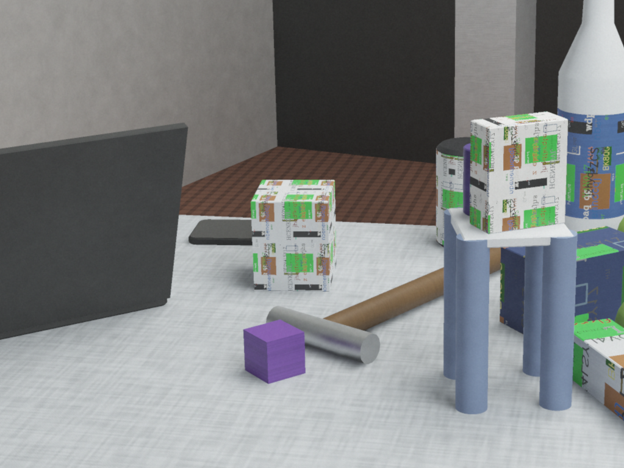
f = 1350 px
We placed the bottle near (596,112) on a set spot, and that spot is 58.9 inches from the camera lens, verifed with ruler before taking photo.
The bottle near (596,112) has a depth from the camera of 58.9 inches.
